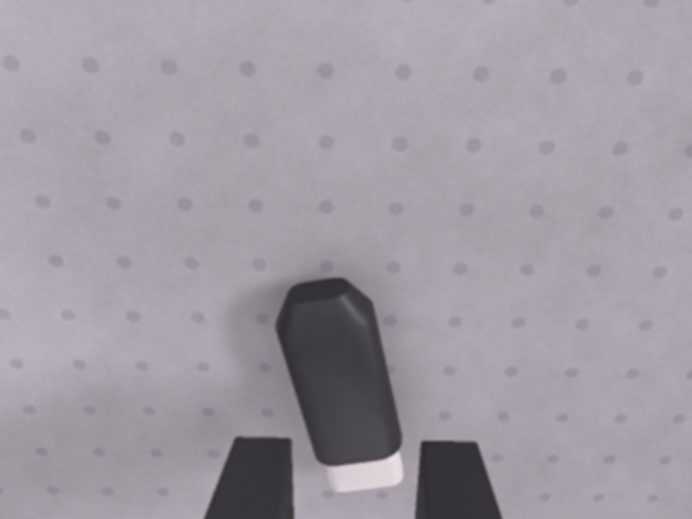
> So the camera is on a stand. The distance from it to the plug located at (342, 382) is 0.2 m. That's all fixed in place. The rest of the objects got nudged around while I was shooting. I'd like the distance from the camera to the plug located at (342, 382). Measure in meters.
0.2
